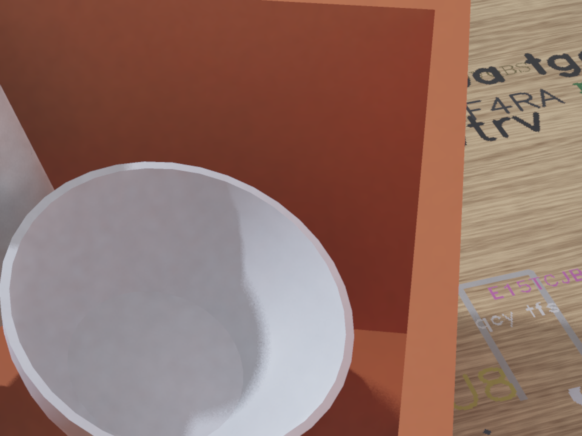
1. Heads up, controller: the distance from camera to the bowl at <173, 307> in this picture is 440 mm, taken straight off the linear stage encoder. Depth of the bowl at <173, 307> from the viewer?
The stated value is 440 mm.
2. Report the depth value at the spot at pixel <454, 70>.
That's 399 mm.
